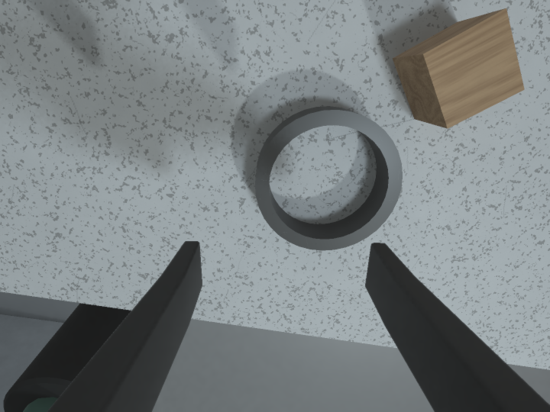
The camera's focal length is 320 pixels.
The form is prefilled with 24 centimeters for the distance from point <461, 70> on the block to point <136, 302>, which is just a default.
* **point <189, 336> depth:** 135.6 centimeters.
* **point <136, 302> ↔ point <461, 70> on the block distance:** 27.4 centimeters.
